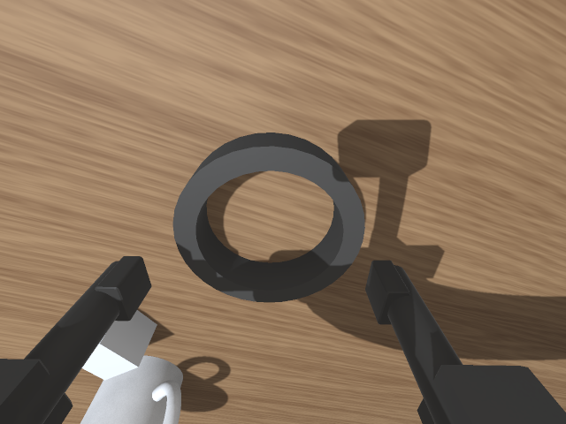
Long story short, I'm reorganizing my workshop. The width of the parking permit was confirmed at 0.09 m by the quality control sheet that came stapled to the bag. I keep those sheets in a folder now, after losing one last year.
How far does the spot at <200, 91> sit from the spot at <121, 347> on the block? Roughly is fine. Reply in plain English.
Around 0.17 m.

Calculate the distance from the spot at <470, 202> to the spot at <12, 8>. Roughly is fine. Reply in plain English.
Around 0.24 m.

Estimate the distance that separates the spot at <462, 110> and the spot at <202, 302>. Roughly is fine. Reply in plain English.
That's roughly 0.2 m.

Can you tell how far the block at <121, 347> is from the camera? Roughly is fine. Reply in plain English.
Depth: 0.17 m.

